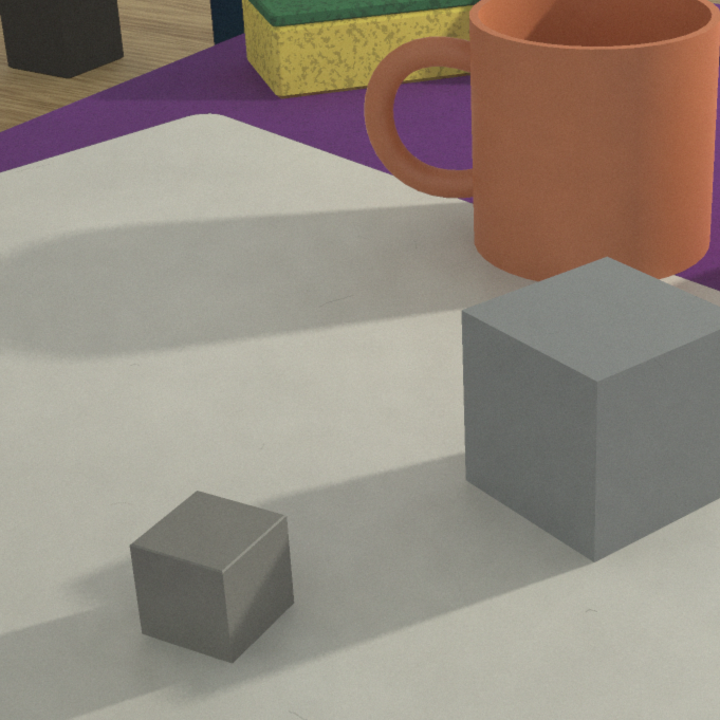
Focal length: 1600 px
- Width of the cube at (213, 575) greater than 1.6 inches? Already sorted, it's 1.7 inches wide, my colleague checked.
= Yep.
